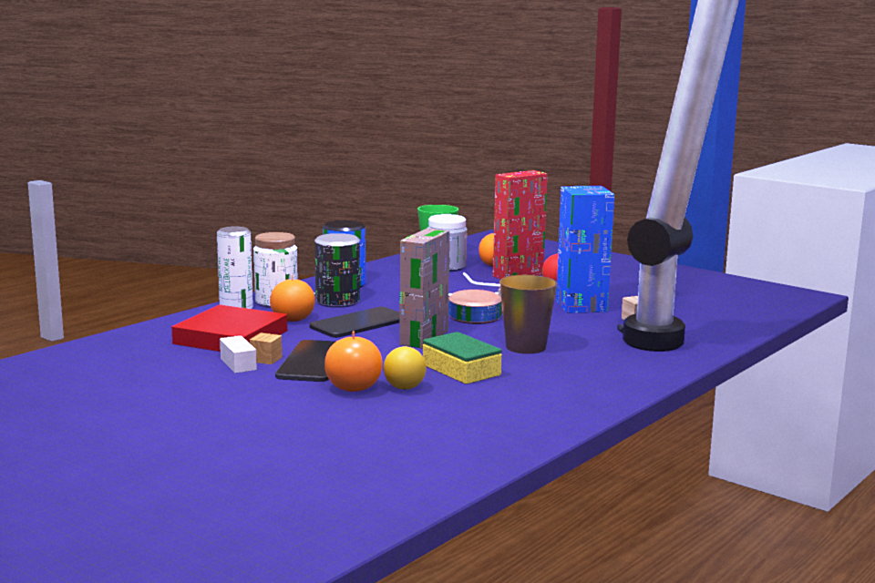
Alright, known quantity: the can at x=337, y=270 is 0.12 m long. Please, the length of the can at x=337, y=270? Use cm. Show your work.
Real span ~ 12.0 cm (as stated)
No estimate is needed, so the answer is 12.0 cm.
